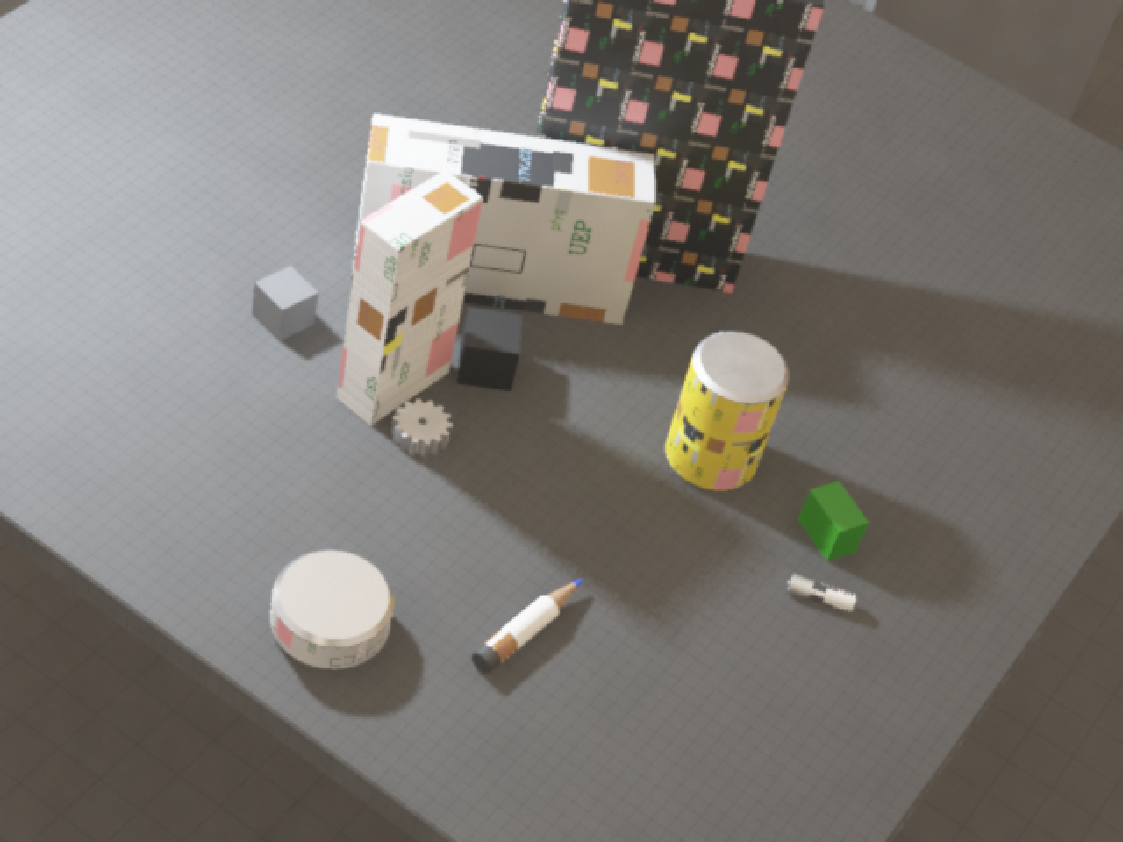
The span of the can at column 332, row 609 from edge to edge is 0.08 m.
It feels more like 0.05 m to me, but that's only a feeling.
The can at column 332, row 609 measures 0.08 m across.
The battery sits 1.62 m from the camera.
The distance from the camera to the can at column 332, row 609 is 1.51 m.
